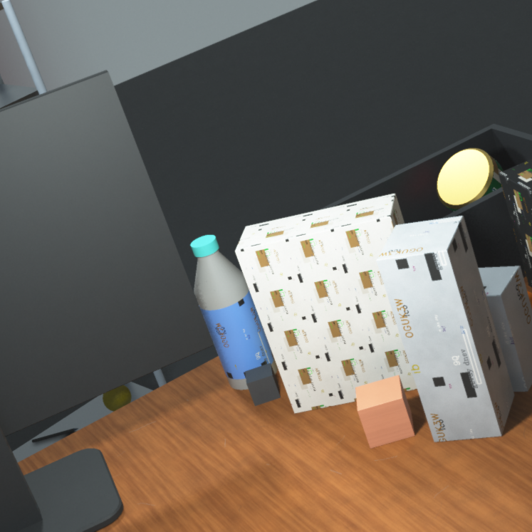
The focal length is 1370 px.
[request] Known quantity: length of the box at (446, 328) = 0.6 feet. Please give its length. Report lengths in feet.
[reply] 0.6 feet.
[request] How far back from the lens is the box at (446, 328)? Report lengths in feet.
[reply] 3.5 feet from the camera.
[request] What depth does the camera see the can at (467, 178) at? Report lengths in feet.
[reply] The depth is 4.4 feet.
